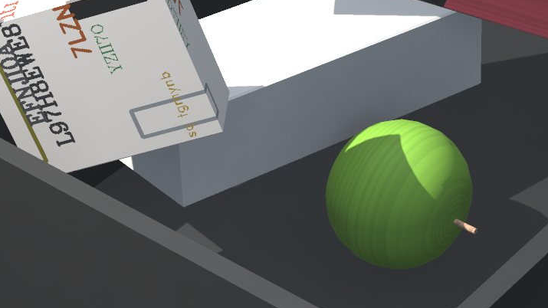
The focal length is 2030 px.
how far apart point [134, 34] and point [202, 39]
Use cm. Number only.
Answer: 3.5
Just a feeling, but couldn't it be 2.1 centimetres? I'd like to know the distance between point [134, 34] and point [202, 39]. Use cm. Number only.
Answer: 3.5
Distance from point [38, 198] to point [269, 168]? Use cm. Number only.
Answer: 12.9
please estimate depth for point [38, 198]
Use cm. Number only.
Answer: 72.4
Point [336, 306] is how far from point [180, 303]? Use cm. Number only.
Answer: 14.9
